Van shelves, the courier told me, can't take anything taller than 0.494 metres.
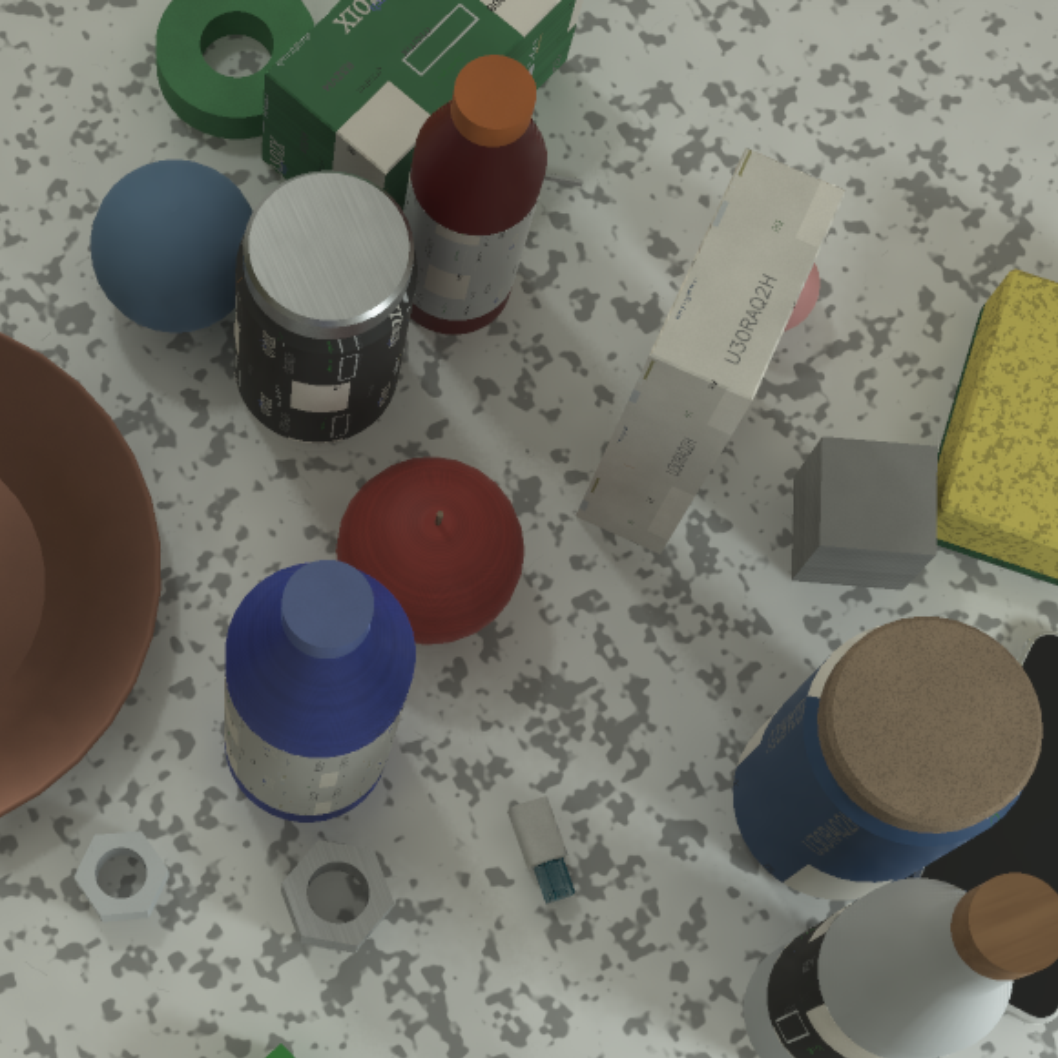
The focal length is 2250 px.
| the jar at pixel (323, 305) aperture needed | 0.066 metres |
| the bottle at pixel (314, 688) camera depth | 0.757 metres |
